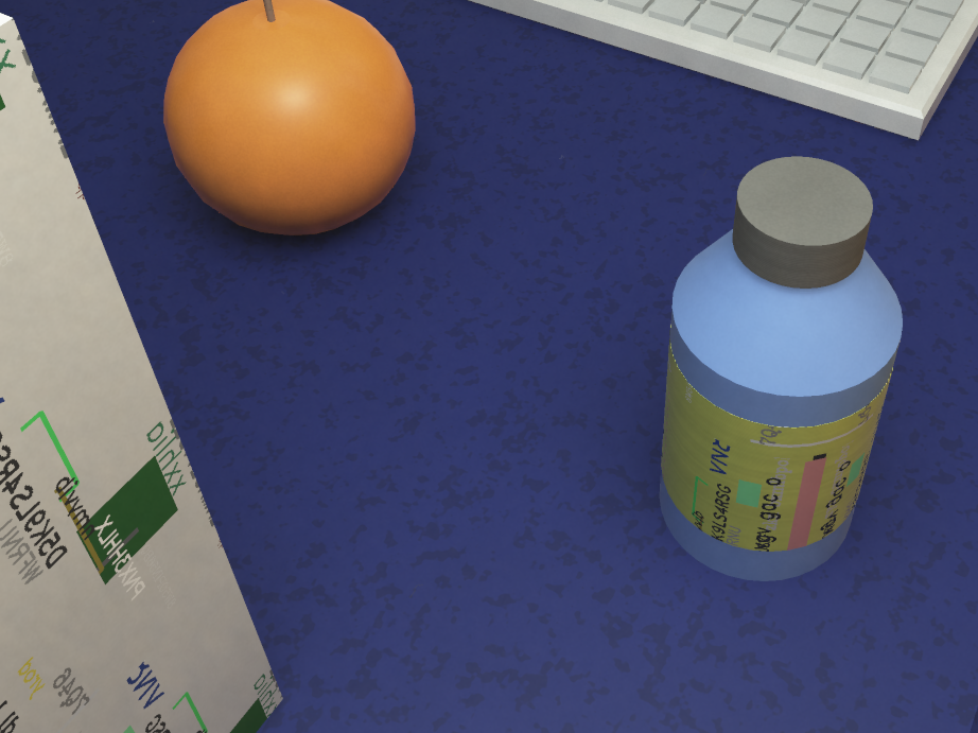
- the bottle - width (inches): 2.1
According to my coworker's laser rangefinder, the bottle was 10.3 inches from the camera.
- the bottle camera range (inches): 10.3
